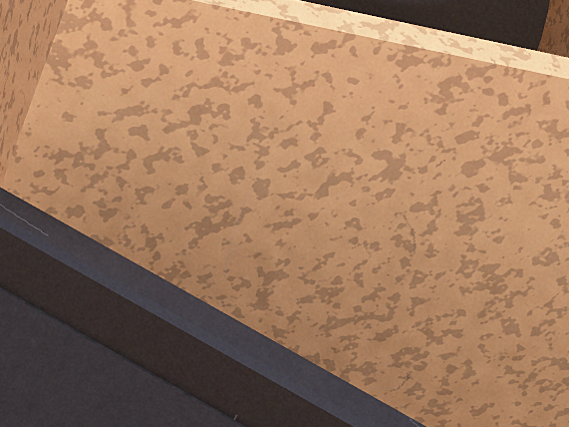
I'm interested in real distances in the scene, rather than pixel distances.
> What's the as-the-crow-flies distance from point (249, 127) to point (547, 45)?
The straight-line distance between point (249, 127) and point (547, 45) is 28.3 cm.
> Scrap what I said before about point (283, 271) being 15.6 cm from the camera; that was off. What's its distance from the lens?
In camera coordinates, point (283, 271) has a depth of 31.4 cm.
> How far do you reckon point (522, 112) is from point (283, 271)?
Taking depth into account, point (522, 112) and point (283, 271) are 4.6 cm apart.
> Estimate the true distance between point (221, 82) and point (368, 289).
As the crow flies, point (221, 82) to point (368, 289) is 5.1 cm.
